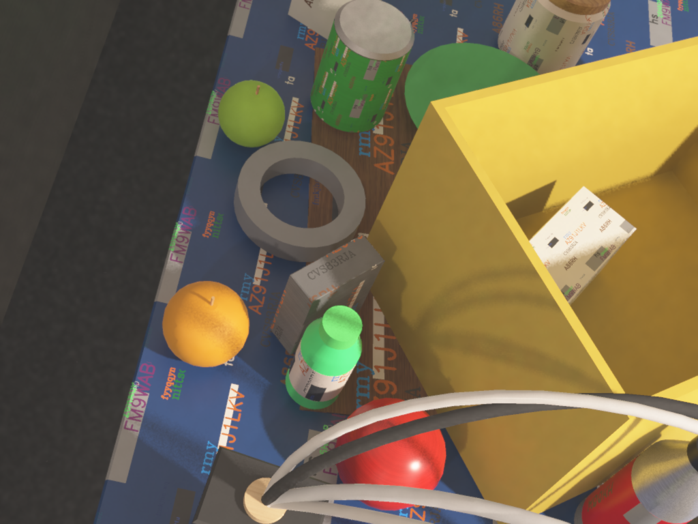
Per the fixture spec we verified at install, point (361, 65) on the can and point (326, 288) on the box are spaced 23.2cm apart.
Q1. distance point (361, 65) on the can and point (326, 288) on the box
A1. 23.2cm

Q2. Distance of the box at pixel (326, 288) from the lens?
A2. 79.8cm

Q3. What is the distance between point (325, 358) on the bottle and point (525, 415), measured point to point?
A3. 15.2cm

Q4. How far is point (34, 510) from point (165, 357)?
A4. 89.1cm

